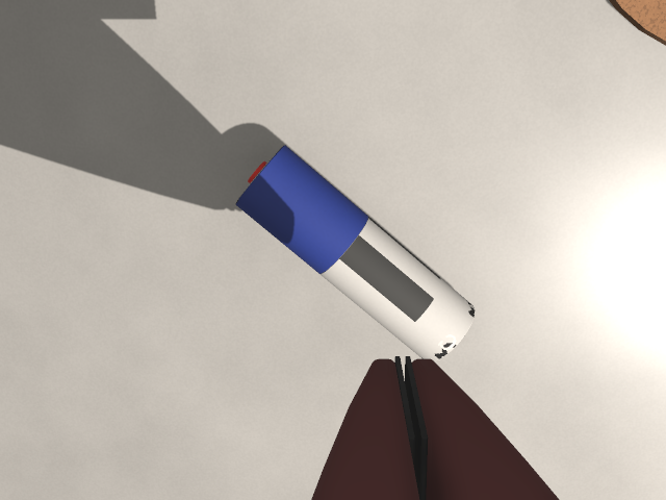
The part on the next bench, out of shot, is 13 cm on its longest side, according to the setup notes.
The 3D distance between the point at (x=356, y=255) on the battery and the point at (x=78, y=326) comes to 9.7 cm.
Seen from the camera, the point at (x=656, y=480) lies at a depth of 19.5 cm.
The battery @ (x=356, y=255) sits 15.8 cm from the camera.
